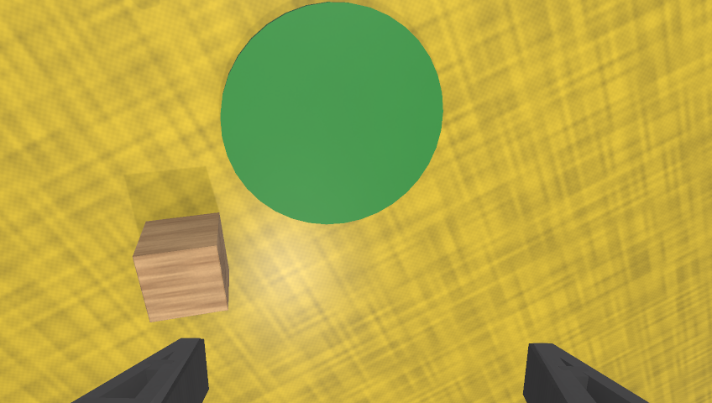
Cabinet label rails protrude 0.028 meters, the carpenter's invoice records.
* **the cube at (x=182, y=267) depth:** 0.18 meters
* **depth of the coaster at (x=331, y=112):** 0.195 meters
